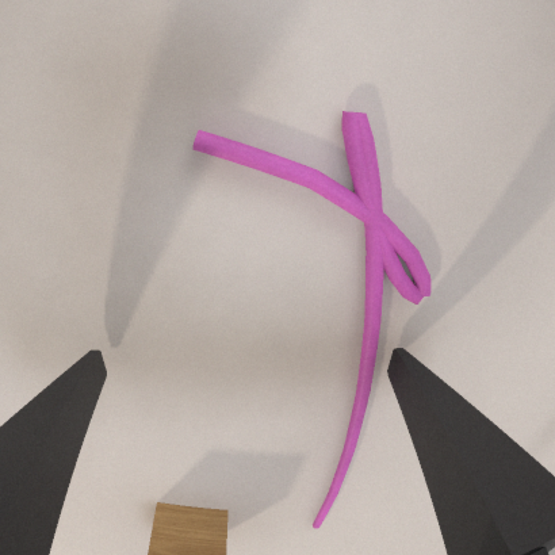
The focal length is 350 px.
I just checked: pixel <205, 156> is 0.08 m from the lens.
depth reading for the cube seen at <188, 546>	0.14 m
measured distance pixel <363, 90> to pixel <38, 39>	0.08 m
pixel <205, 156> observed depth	0.08 m
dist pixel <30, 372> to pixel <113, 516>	0.13 m
